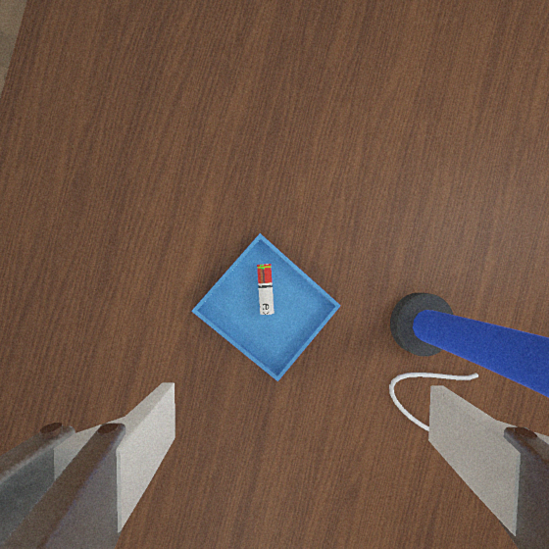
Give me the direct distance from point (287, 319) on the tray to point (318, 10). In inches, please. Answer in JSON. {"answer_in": 16.7}
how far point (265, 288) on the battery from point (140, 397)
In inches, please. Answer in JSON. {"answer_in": 8.4}
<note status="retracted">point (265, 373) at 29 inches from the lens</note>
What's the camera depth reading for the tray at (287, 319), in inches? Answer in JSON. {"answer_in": 14}
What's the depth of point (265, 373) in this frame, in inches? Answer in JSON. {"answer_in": 14}
